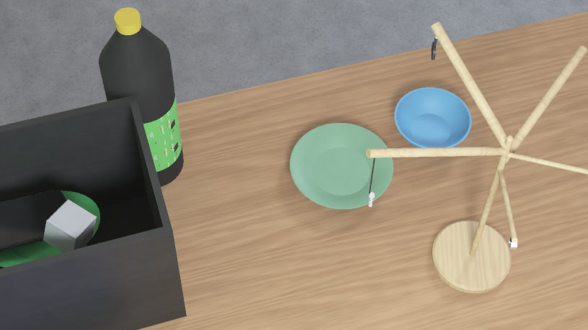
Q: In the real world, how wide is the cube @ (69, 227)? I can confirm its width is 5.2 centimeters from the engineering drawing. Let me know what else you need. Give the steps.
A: Physical size = 5.2 cm (from the question)
So the width is 5.2 cm.
